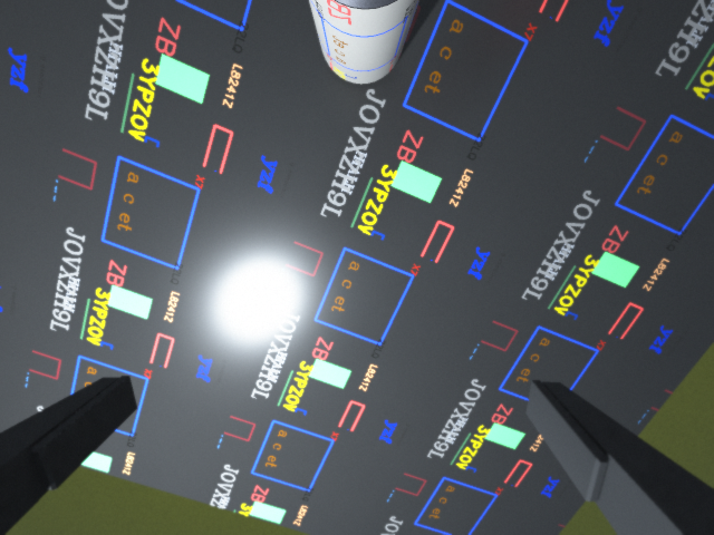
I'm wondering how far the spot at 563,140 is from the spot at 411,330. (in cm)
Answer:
22 centimetres
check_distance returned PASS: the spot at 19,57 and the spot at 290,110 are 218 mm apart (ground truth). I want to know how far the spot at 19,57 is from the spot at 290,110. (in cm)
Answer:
21.8 centimetres
